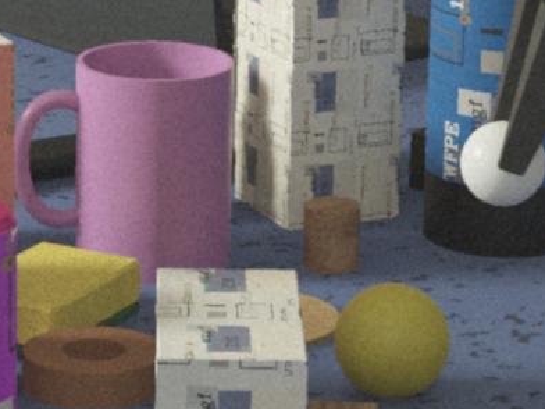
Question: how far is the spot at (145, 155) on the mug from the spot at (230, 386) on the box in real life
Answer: A straight line from the spot at (230, 386) on the box to the spot at (145, 155) on the mug would be 0.34 m long.

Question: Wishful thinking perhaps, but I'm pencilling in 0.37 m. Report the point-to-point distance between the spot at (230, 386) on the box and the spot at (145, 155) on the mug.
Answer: The direct distance between the spot at (230, 386) on the box and the spot at (145, 155) on the mug works out to 0.34 m.

